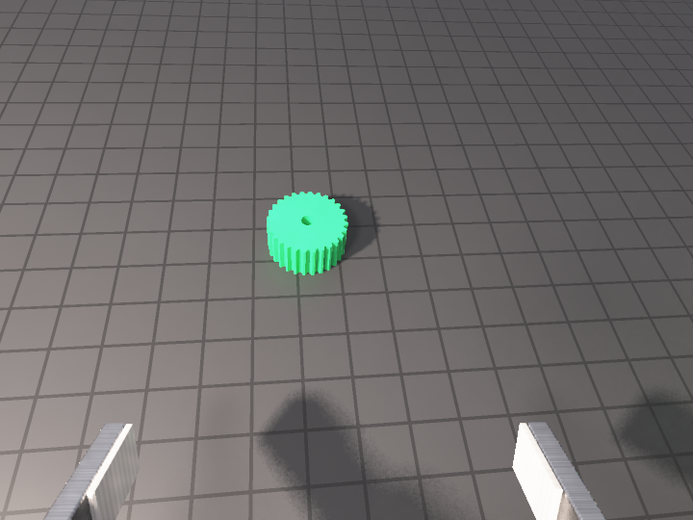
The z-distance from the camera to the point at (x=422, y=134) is 316 mm.
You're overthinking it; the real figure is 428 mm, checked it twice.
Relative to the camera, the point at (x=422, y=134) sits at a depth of 428 mm.
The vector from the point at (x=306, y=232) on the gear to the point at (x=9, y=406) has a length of 187 mm.
